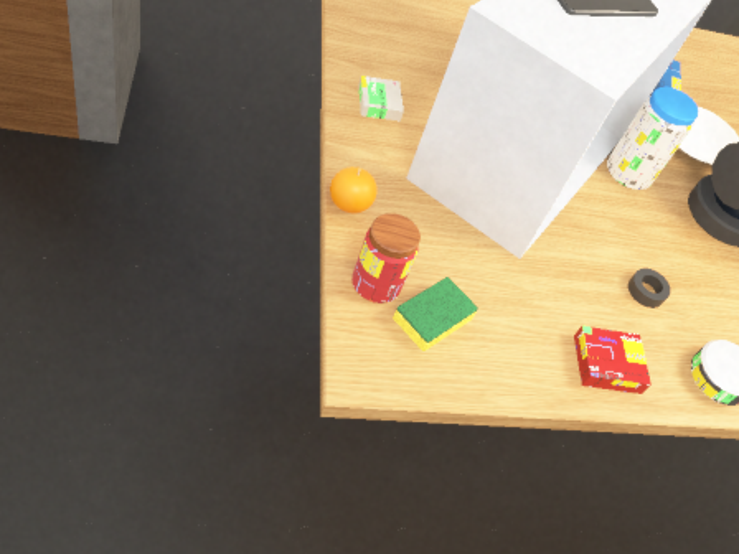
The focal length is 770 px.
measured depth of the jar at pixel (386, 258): 35 inches
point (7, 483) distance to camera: 65 inches
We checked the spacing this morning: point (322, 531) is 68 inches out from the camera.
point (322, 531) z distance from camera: 68 inches
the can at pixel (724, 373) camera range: 38 inches
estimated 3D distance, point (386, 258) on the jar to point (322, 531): 41 inches
